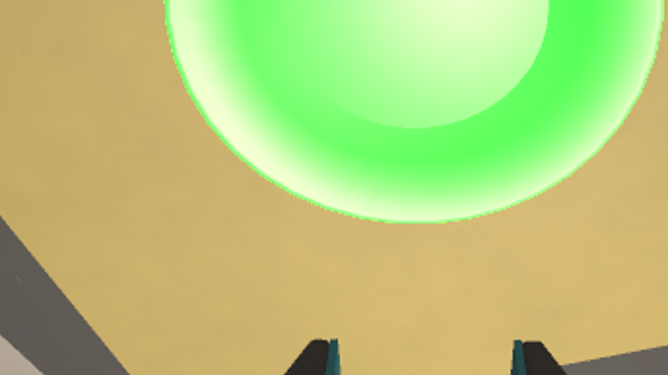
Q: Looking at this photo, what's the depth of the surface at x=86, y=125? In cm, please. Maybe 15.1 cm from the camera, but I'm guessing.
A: 40.4
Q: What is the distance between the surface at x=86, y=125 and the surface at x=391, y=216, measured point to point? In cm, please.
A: 16.4
